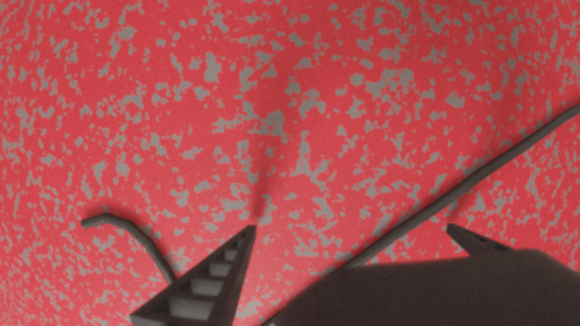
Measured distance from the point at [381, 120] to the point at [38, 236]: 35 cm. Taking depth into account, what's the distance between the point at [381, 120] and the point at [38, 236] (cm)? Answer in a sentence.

The Euclidean distance from the point at [381, 120] to the point at [38, 236] measures 35 cm.

